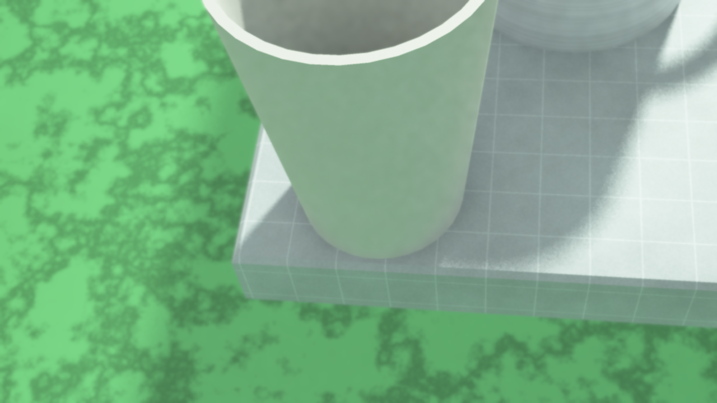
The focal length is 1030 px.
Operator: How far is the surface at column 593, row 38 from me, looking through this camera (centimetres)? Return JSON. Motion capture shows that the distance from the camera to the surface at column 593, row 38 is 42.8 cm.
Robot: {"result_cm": 42.8}
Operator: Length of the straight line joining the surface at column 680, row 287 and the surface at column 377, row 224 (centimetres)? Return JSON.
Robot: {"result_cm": 11.3}
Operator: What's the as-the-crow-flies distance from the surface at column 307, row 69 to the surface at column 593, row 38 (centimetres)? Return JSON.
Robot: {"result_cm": 19}
